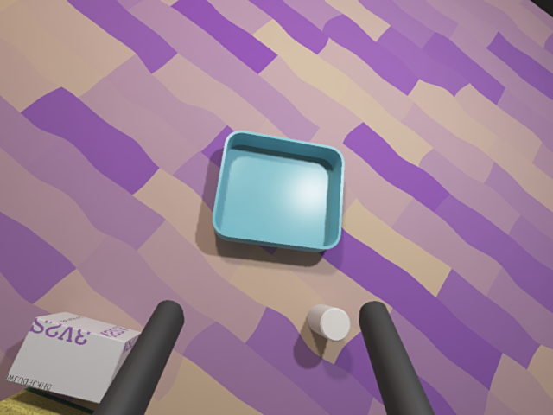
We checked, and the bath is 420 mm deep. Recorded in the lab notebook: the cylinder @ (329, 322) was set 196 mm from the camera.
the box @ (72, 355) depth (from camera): 168 mm
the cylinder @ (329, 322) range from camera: 196 mm
